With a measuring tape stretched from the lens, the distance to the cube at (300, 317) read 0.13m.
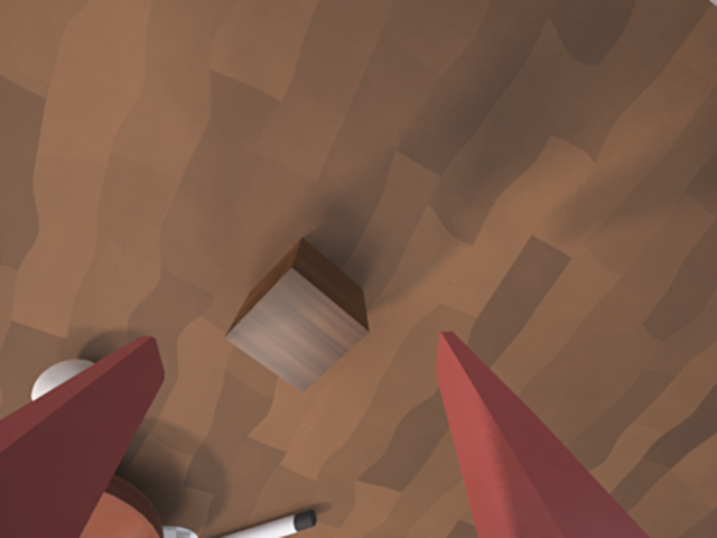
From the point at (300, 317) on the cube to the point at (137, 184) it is 0.088m.
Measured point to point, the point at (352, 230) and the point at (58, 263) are 0.129m apart.
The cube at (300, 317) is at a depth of 0.13m.
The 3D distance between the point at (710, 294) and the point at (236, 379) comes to 0.242m.
